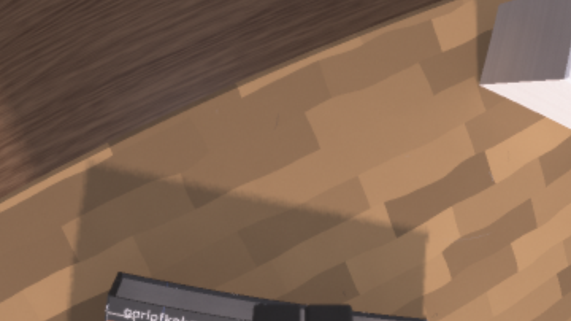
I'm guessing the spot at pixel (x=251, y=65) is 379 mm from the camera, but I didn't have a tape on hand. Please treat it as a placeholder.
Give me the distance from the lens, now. 944 mm
